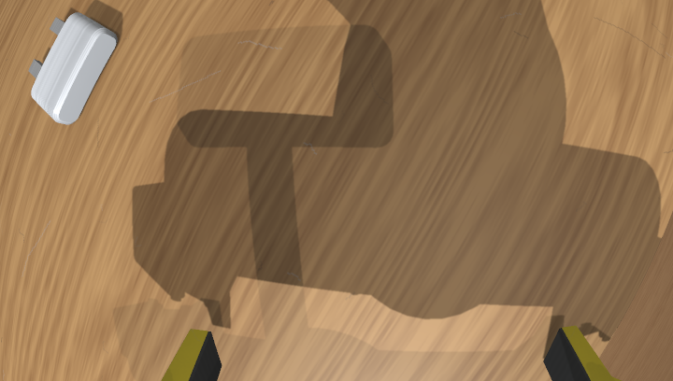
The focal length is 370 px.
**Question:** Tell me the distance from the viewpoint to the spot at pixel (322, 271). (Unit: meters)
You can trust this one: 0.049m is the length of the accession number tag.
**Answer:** Looks like 0.117m.

